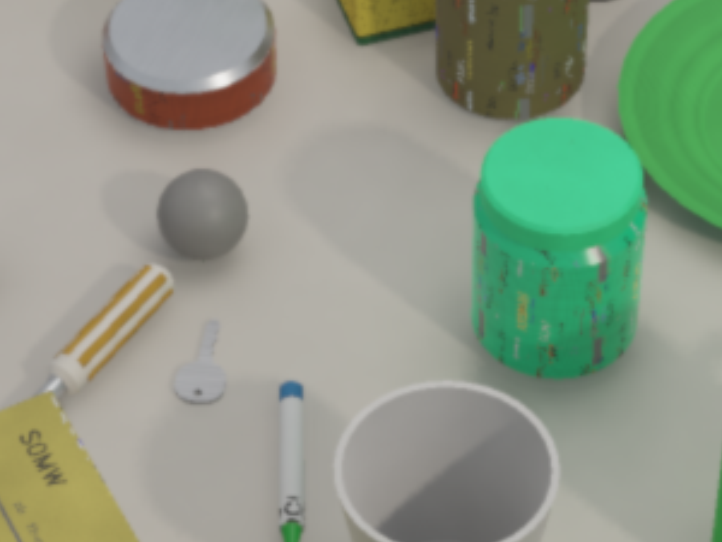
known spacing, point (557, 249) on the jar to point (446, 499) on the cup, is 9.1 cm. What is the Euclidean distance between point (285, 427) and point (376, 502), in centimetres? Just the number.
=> 6.6
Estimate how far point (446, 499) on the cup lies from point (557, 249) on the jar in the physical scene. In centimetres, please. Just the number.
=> 9.1
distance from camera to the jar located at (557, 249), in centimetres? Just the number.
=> 91.4
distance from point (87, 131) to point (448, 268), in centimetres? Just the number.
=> 15.6
